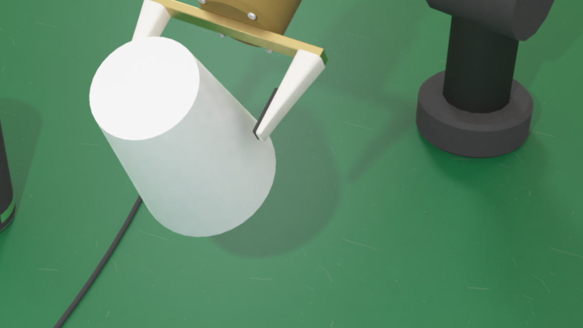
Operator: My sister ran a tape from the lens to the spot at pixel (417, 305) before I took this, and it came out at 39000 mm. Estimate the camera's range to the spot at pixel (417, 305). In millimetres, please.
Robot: About 774 mm, going by the photo. Is 39000 mm a typo?
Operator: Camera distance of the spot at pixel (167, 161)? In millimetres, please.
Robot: Its depth is about 573 mm.
